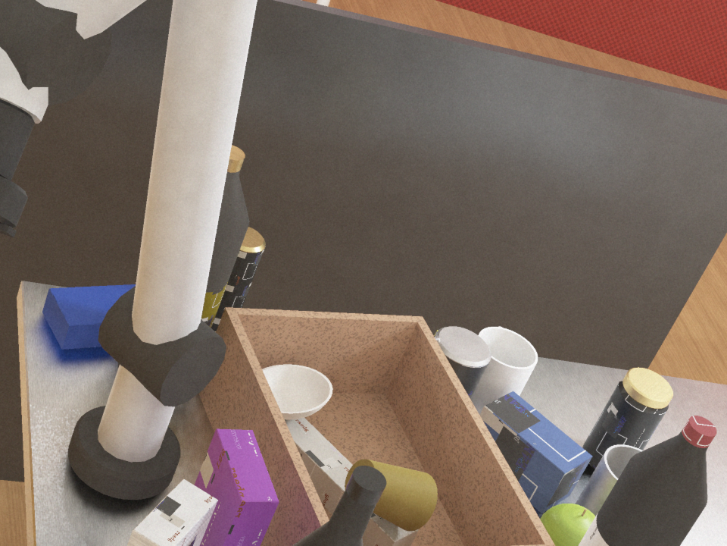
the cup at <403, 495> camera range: 1.6 m.
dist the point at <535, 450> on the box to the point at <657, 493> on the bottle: 0.3 m.
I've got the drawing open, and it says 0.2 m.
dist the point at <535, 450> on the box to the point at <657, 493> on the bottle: 0.2 m.
